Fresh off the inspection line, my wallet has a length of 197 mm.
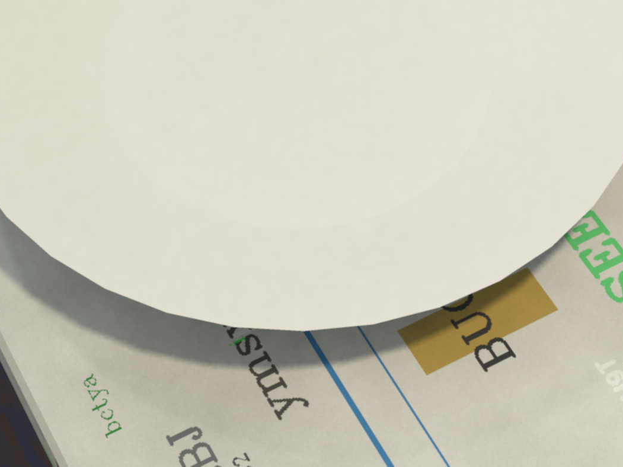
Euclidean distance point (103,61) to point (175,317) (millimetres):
95
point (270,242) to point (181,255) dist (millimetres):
27
